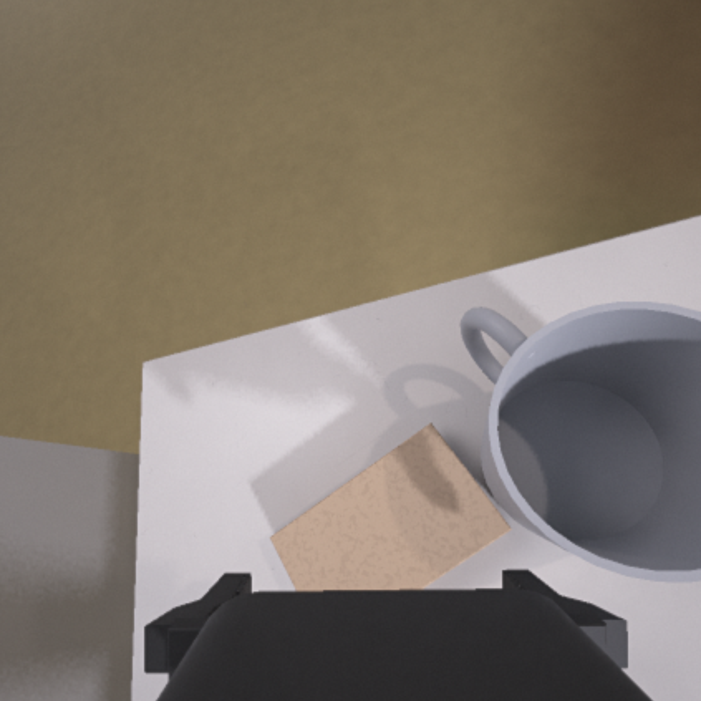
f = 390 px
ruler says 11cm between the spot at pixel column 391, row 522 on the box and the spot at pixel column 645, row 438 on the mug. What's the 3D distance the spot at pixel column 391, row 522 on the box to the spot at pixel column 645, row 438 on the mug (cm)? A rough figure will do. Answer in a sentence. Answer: A string stretched from the spot at pixel column 391, row 522 on the box to the spot at pixel column 645, row 438 on the mug would measure 11cm.
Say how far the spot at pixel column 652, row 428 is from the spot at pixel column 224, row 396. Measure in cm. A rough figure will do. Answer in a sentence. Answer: A string stretched from the spot at pixel column 652, row 428 to the spot at pixel column 224, row 396 would measure 21cm.
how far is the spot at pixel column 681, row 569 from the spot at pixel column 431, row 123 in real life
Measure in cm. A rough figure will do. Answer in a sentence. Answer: As the crow flies, the spot at pixel column 431, row 123 to the spot at pixel column 681, row 569 is 119cm.
